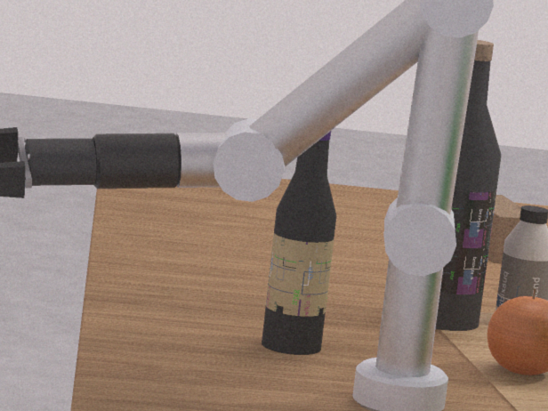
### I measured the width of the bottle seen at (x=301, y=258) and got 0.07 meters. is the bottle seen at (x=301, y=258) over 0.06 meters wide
yep

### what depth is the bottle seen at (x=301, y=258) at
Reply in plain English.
3.02 meters.

